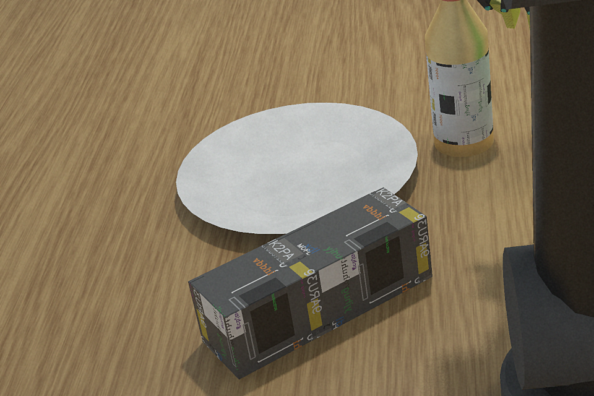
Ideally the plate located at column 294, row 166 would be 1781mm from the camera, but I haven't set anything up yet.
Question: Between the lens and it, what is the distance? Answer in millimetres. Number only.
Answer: 1283

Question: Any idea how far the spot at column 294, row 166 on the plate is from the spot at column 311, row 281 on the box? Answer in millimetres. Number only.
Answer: 294

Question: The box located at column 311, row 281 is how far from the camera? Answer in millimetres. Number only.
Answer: 1009

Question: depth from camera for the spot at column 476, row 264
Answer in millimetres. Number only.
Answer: 1098

